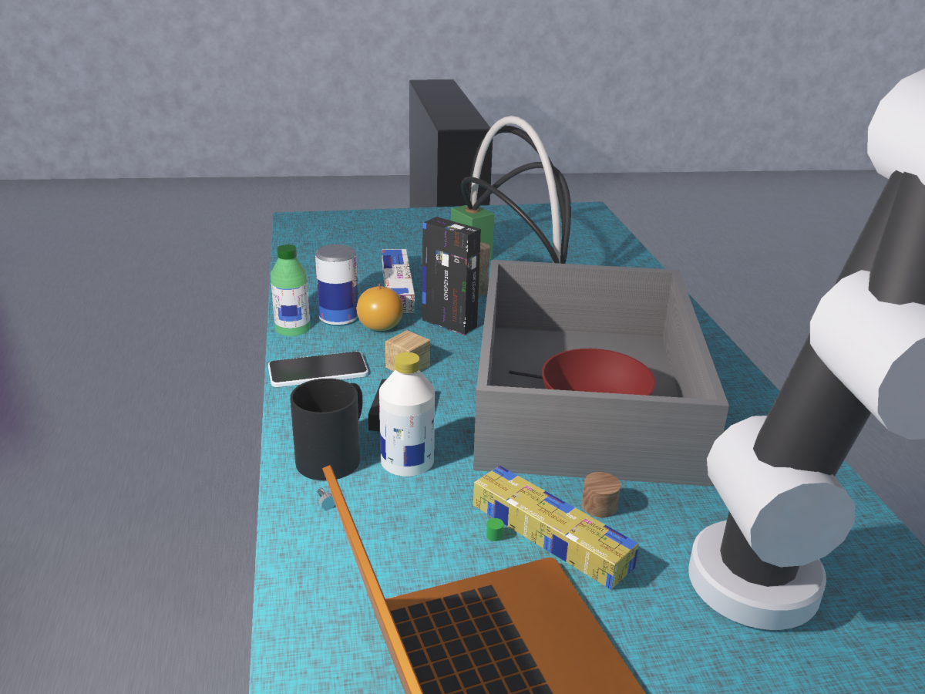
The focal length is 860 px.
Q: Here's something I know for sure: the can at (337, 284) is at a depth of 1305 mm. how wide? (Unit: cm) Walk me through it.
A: Depth: about 130.5 cm, as given
Edge pixels: (317, 285), (357, 284)
Span in the image = sqrt((357 - 317)^2 + (285 - 284)^2) = 40 px
Physical span = depth * span in the image / focal length = 130.5 * 40 / 860 = 6.1 cm
